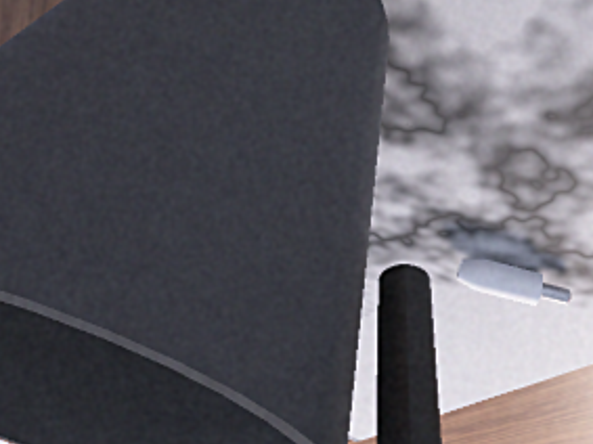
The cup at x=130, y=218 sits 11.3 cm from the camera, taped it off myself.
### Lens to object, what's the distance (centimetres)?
11.3

